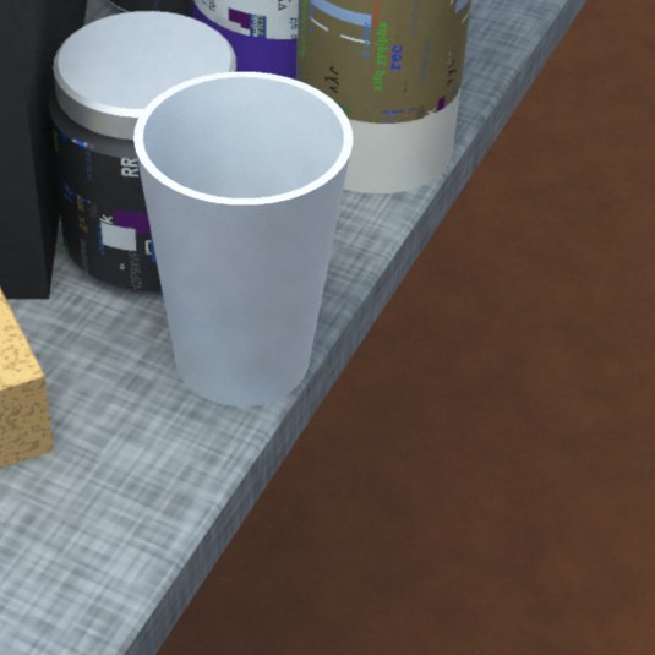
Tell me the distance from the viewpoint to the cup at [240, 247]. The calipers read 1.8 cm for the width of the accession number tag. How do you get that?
True size: about 6.8 cm
Edges: (155, 254), (336, 221)
Apparent size = sqrt((336 - 155)^2 + (254 - 221)^2) = 184 px
Focal length: about 1500 px
Depth = focal length * true size / apparent size = 1500 * 6.8 / 184 = 55.4 cm
